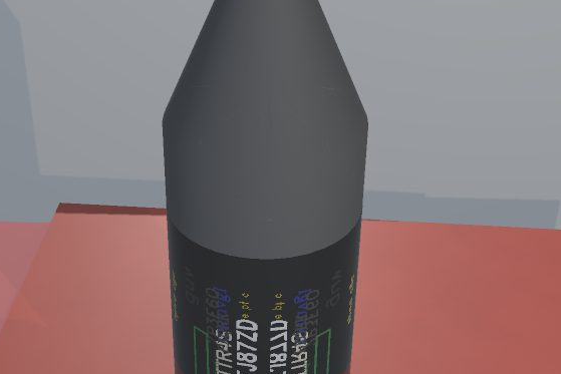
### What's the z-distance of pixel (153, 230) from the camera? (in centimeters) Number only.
61.7

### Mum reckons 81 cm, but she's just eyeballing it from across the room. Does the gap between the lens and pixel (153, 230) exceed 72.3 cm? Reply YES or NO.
NO.

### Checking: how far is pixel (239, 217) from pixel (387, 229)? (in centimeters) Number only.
29.6

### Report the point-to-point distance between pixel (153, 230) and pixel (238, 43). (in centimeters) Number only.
31.1

